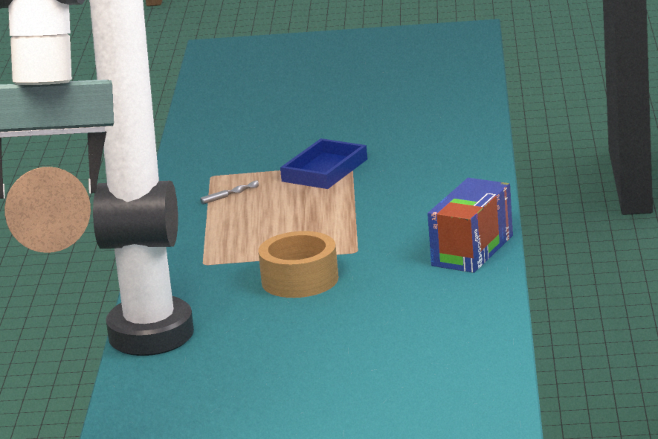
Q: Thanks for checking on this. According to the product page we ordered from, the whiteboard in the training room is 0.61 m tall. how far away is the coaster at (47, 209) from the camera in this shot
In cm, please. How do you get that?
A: True size ≈ 8.9 cm
Edge pixels: (9, 190), (85, 228)
Size in the image = √((85 − 9)² + (228 − 190)²) = 85 px
Focal length ≈ 2260 px
Distance = focal length × true size / size in the image = 2260 × 8.9 / 85 = 236.6 cm
